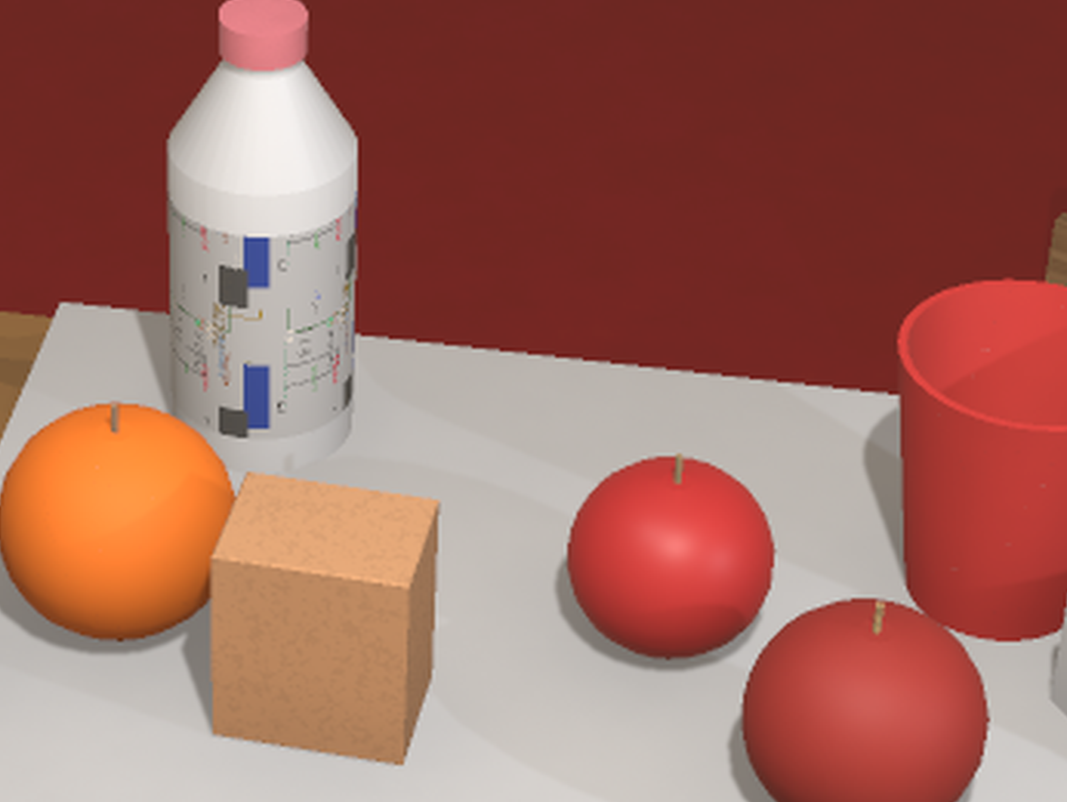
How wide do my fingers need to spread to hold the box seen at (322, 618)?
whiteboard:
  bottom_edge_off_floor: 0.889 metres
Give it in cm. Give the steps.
Depth ≈ 111.3 cm
Opposite edges: (214, 602), (433, 633)
Size in the image = √((433 - 214)² + (633 - 602)²) = 221 px
Focal length ≈ 3530 px
Real size = depth × size in the image / focal length = 111.3 × 221 / 3530 = 7.0 cm
